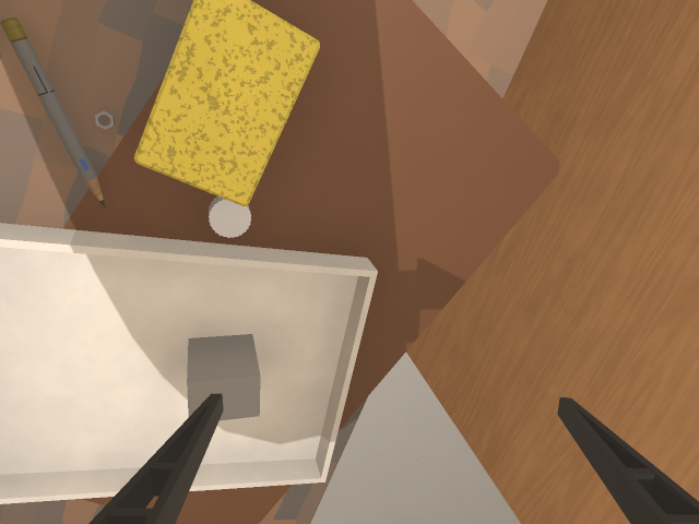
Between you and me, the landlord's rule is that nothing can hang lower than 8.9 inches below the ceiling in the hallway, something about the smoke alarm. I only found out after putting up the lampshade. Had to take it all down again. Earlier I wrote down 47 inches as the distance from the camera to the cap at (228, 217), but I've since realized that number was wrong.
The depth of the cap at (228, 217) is 12.8 inches.
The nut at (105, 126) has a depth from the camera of 11.5 inches.
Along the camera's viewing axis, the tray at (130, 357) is 14.1 inches out.
